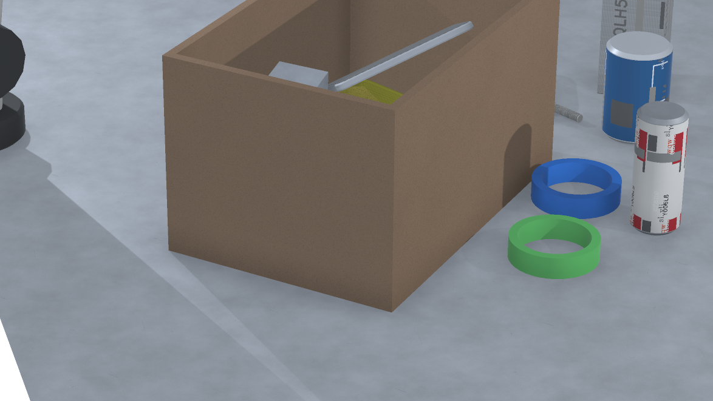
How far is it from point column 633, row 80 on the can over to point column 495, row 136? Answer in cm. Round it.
approximately 24 cm
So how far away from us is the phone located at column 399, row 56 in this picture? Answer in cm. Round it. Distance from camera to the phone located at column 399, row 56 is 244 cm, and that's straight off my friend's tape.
244 cm
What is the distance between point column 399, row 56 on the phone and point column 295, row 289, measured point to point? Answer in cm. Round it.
approximately 26 cm
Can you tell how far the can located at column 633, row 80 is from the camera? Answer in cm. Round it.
approximately 264 cm
